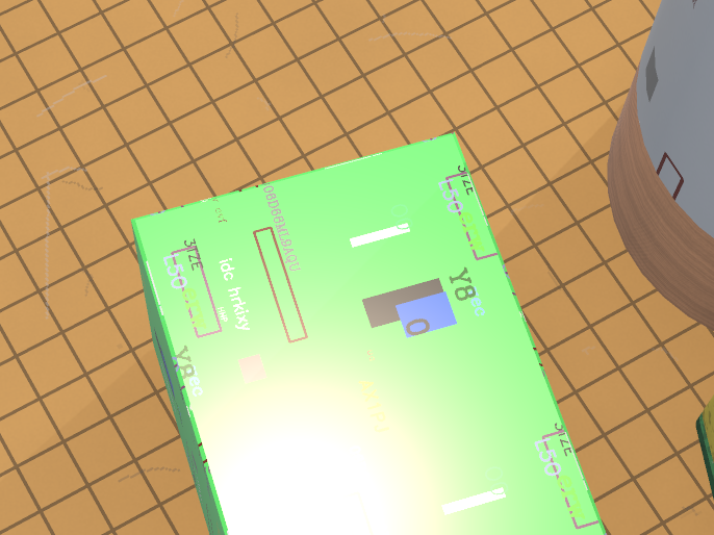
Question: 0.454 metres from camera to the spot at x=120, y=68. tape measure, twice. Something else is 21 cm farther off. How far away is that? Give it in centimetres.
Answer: 66.4 cm.

